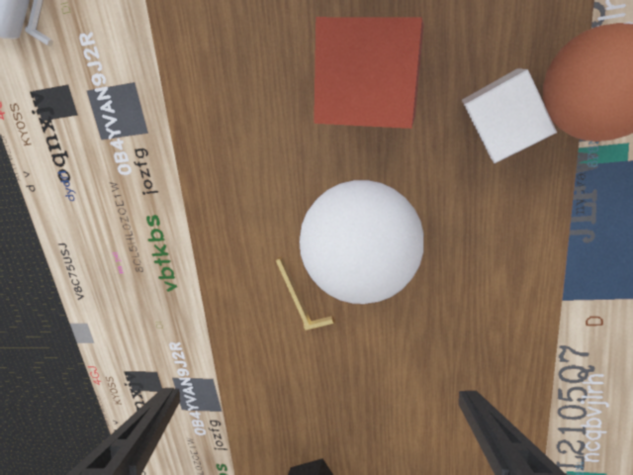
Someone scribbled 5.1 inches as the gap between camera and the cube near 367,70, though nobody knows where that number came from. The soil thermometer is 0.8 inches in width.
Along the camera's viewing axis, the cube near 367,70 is 7 inches out.
